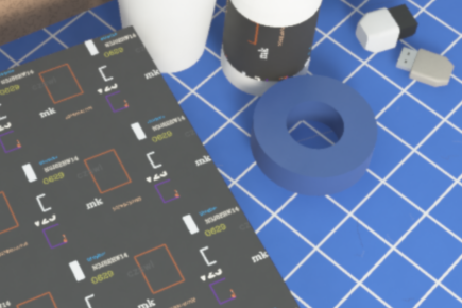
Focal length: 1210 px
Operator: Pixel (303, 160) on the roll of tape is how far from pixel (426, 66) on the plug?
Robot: 10.9 cm
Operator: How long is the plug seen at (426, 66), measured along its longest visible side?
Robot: 3 cm
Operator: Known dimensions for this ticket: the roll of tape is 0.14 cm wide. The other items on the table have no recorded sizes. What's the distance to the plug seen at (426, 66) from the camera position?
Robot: 70.7 cm
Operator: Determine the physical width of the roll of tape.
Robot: 0.14 cm can't be right. It looks like about 6.7 cm.
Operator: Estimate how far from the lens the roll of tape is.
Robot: 65.1 cm
